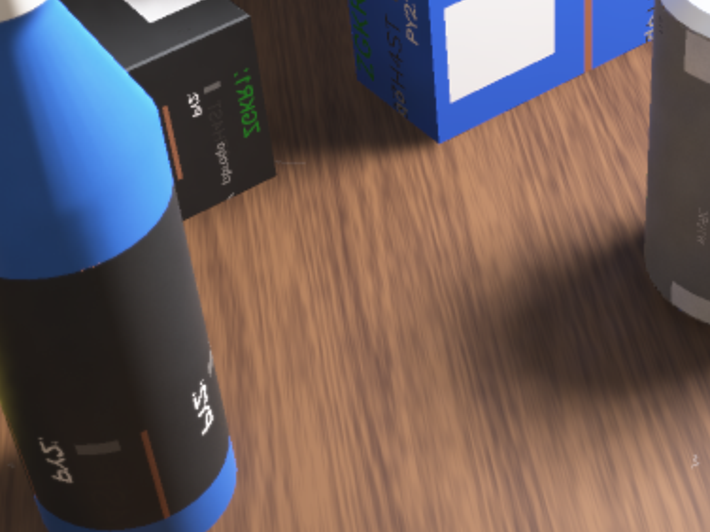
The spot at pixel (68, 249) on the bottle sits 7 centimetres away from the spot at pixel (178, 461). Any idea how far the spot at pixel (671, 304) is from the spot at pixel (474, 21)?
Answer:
About 10.2 centimetres.
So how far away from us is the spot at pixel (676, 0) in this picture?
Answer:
About 35.9 centimetres.
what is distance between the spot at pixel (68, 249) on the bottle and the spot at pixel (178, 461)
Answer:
7 centimetres.
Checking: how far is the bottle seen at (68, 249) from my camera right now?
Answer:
About 30.2 centimetres.
